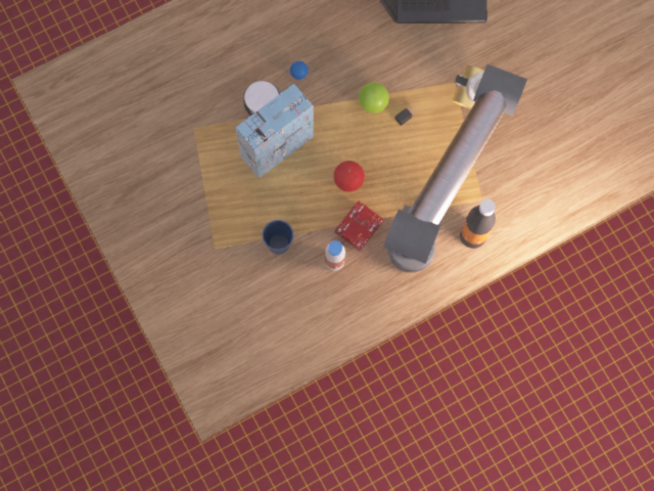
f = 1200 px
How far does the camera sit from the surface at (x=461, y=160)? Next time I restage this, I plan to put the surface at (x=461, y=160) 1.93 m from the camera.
2.33 m
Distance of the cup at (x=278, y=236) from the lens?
2.66 m
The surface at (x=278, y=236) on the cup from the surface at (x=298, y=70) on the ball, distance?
0.39 m
